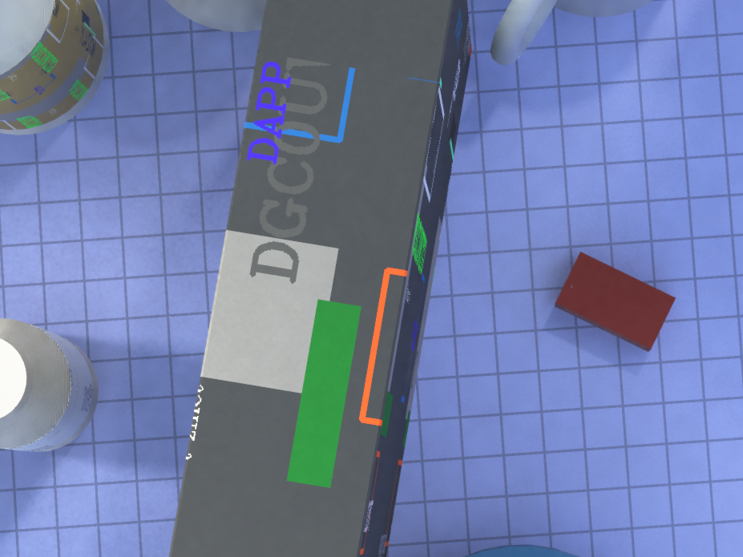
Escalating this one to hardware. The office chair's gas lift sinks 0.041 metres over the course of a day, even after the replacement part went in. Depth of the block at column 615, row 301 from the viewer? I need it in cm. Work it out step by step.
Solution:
True span: about 4.0 cm
Endpoints: (567, 279), (662, 325)
Span in pixels = sqrt((662 - 567)^2 + (325 - 279)^2) = 106 px
Focal length: about 2710 px
Distance = focal length * true span / span in pixels = 2710 * 4.0 / 106 = 102.3 cm
